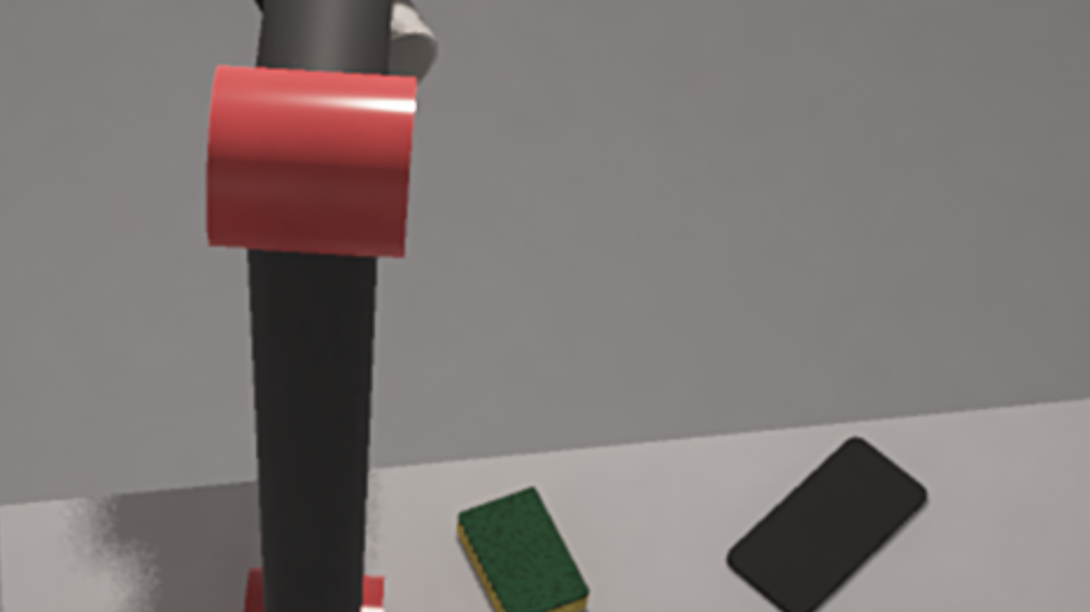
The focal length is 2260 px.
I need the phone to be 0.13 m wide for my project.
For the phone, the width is 0.07 m.
